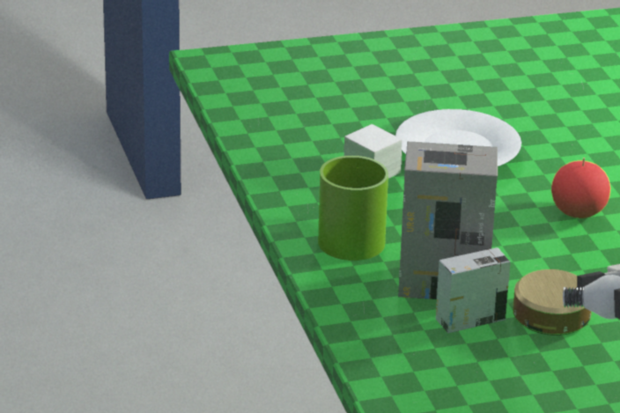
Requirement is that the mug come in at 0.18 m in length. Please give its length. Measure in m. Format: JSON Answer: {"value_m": 0.12}
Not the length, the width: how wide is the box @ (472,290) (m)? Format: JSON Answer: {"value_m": 0.08}
